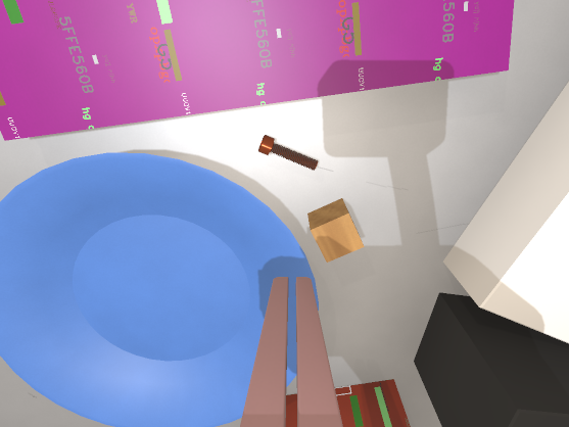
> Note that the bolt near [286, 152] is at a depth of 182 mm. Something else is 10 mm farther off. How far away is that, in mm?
192 mm
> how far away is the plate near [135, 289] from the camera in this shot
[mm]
217 mm
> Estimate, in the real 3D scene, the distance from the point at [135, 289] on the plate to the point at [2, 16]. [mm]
146 mm
